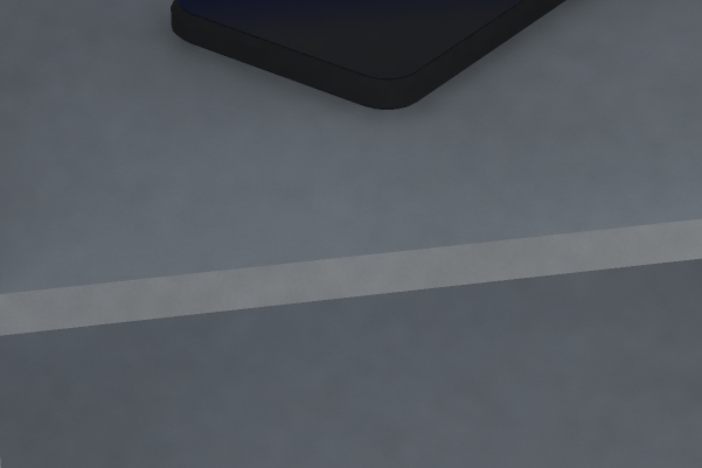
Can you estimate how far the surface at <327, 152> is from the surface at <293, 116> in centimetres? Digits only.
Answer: 2
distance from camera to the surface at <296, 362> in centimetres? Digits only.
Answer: 83
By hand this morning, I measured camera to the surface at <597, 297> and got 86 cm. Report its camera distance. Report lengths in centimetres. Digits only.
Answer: 86
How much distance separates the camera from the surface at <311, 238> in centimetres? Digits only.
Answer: 63
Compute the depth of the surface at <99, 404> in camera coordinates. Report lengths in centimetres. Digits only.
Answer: 81
